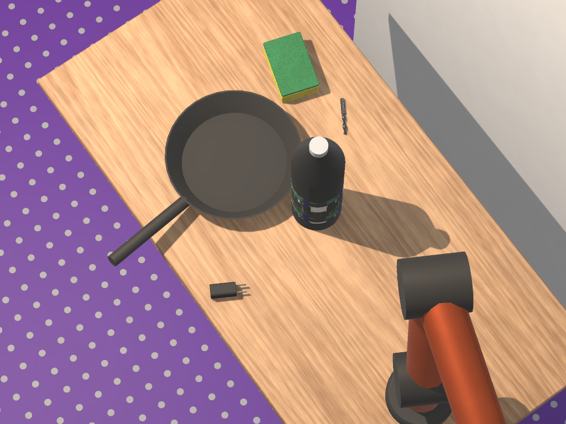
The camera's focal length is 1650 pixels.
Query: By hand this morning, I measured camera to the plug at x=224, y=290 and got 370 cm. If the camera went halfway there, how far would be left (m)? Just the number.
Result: 1.85
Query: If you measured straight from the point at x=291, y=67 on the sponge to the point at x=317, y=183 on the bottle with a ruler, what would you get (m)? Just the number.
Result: 0.47
